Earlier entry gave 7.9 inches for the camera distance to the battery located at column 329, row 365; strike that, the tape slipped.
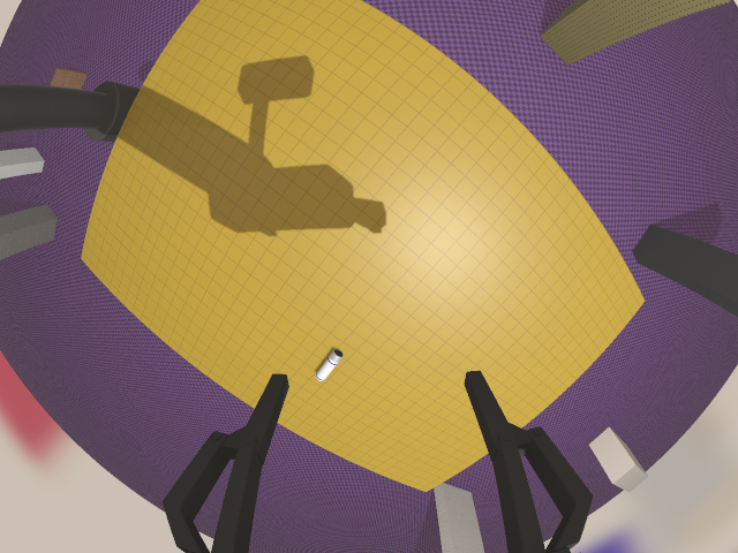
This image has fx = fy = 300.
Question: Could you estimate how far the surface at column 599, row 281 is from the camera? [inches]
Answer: Depth: 13.2 inches.

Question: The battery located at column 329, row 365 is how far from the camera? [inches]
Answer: I'd say 14.5 inches.

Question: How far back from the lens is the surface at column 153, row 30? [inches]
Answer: About 34.5 inches.

